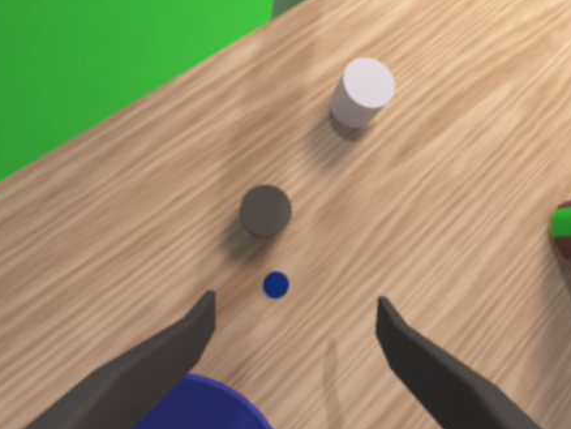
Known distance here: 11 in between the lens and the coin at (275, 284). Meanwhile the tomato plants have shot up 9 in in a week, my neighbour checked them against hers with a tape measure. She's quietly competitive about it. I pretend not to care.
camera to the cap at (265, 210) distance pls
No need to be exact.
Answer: about 11 in
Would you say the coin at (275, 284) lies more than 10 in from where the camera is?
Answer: yes
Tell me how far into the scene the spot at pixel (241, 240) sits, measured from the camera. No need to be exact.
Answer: about 11 in
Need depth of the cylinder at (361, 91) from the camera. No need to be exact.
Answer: about 11 in
